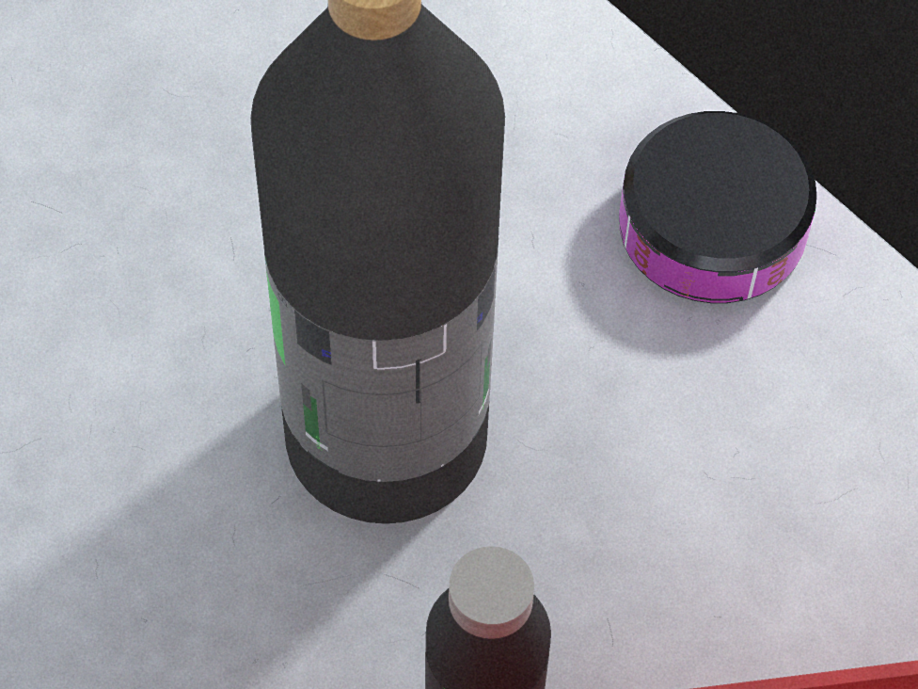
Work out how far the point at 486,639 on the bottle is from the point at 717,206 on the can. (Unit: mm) 279 mm
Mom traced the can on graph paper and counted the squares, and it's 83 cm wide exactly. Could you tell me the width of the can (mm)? That 83 cm doesn't fit this picture. I'd estimate 83 mm.
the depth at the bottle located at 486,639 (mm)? 823 mm
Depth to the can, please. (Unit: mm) 1011 mm
